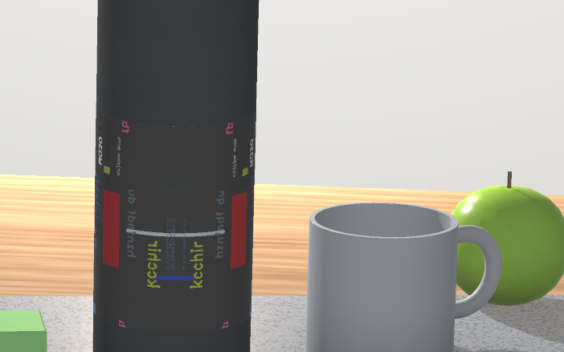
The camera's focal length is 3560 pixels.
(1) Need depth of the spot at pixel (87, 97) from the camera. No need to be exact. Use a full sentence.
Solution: The spot at pixel (87, 97) has a depth from the camera of 5.8 m.
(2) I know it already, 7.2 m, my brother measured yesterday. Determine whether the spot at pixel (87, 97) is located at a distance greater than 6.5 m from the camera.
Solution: Yes.
